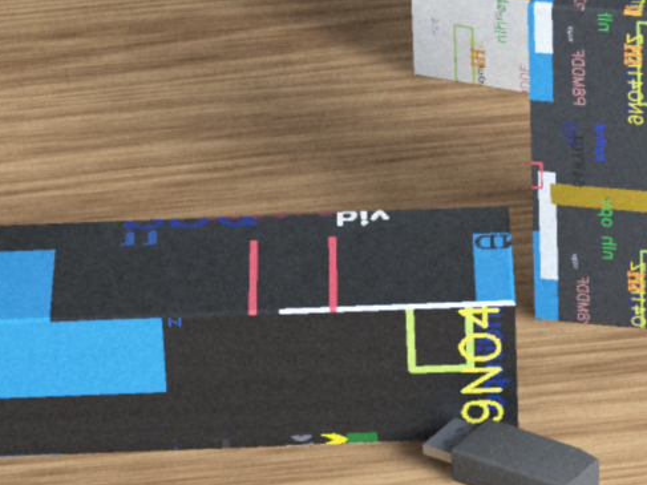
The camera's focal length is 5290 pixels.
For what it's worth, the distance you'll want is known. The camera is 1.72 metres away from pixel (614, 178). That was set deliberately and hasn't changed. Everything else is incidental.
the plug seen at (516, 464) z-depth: 1.66 metres.
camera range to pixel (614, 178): 1.72 metres.
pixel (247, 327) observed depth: 1.67 metres.
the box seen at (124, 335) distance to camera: 1.67 metres.
